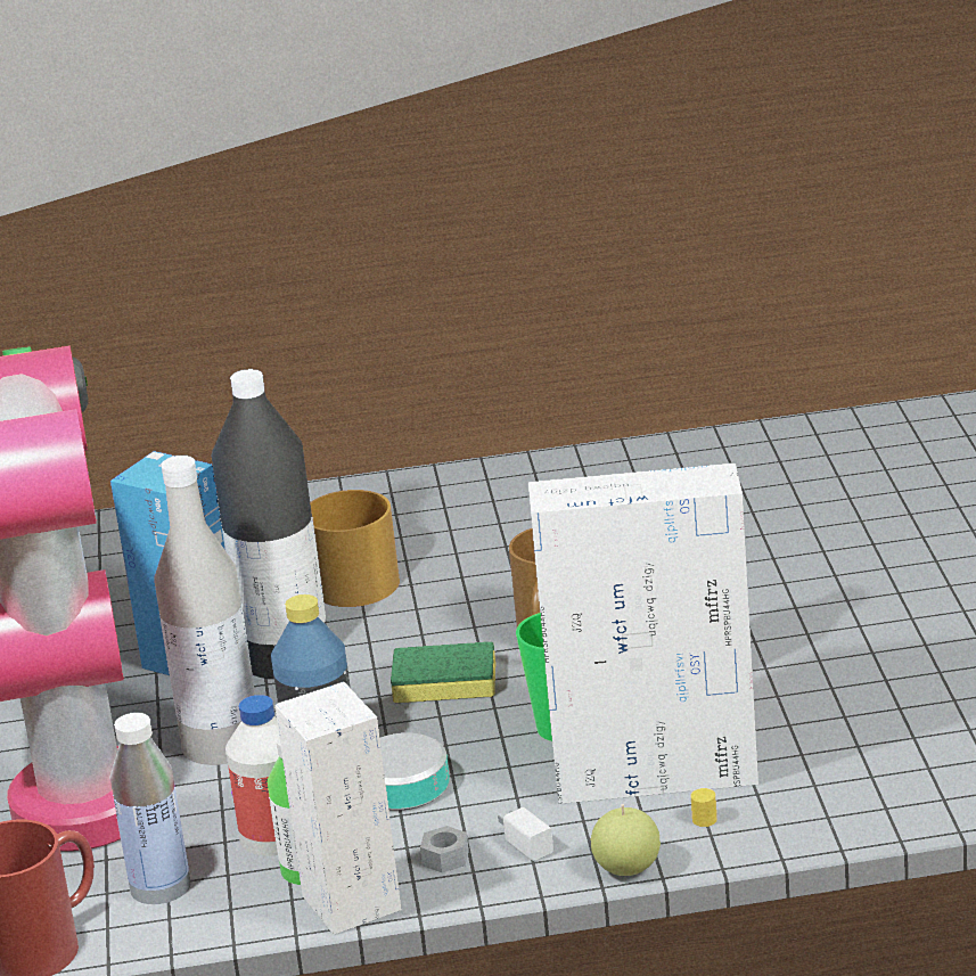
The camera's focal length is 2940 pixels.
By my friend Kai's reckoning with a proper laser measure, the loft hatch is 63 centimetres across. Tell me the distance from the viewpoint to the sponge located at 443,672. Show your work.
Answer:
Actual size ≈ 10.1 cm
Opposite edges: (390, 675), (495, 668)
Size in the image = sqrt((495 - 390)^2 + (675 - 668)^2) = 105 px
Distance = focal length * actual size / size in the image = 2940 * 10.1 / 105 = 282.8 cm
